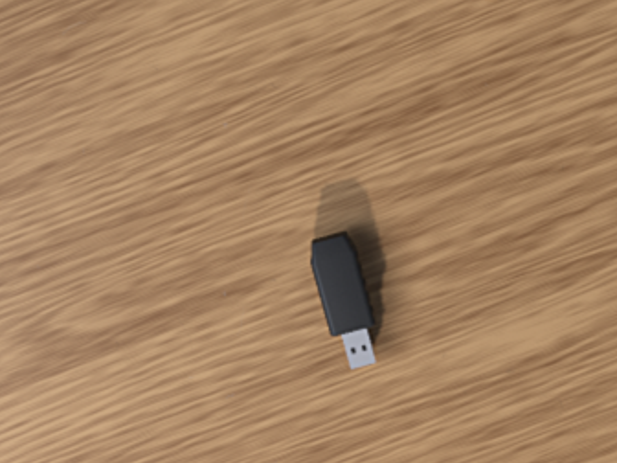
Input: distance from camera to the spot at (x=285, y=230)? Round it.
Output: around 41cm
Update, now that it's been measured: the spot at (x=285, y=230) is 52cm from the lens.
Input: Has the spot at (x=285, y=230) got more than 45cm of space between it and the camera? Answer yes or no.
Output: yes
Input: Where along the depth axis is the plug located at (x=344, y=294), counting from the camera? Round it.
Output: around 51cm
